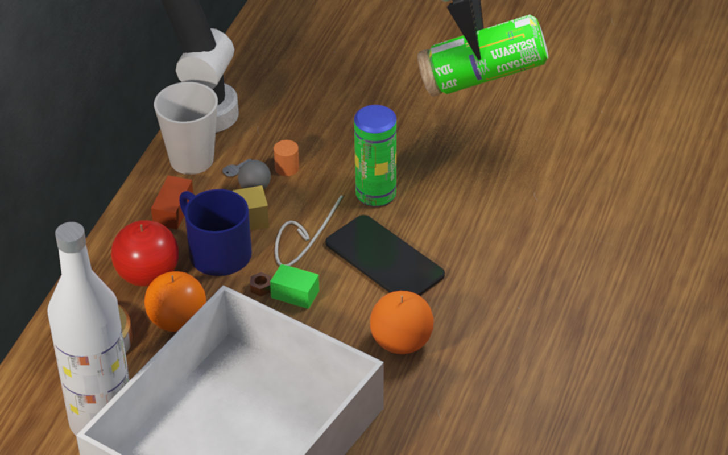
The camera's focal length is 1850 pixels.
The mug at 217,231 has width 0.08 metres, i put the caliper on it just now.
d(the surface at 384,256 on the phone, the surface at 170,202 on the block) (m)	0.3
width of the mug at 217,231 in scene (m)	0.08
